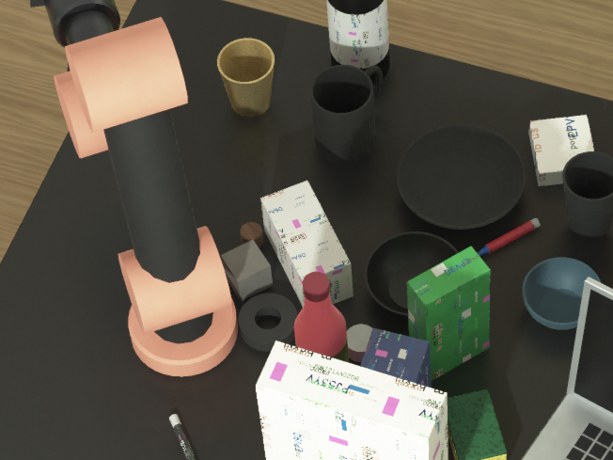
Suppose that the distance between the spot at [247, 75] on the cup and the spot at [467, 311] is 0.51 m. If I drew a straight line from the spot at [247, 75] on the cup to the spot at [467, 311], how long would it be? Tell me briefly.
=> 0.51 m
